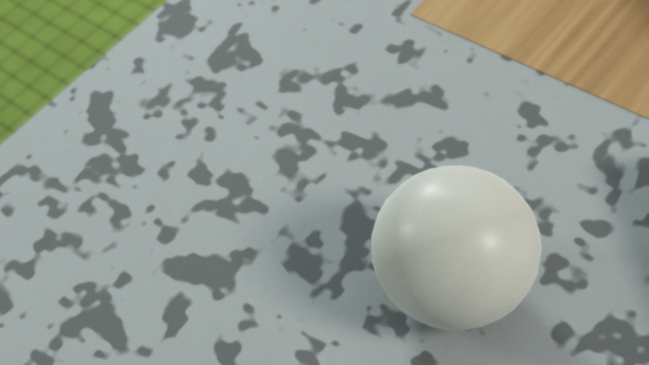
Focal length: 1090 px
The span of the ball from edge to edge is 39 mm.
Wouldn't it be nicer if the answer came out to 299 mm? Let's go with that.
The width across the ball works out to 39 mm.
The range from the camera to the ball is 244 mm.
